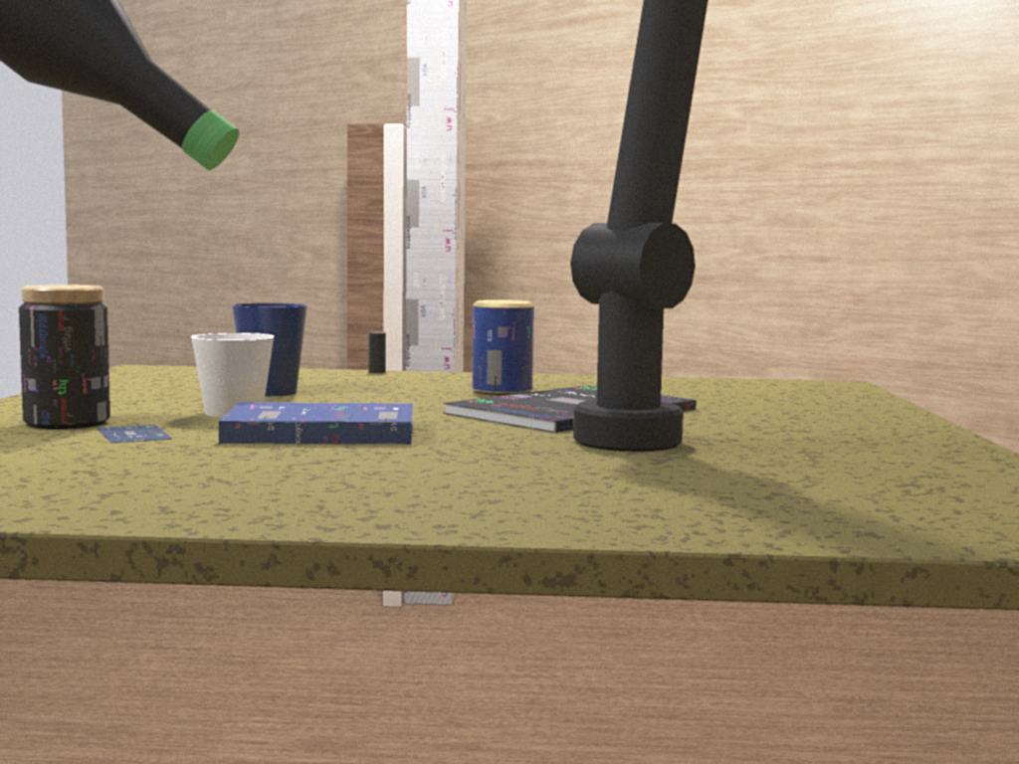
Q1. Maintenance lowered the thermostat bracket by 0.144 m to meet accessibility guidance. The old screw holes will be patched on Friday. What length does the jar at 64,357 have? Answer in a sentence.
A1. That's around 0.135 m.

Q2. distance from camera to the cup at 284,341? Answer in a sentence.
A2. The camera is 1.337 m from the cup at 284,341.

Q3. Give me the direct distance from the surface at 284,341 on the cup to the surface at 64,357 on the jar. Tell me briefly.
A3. Estimated: 0.295 m.

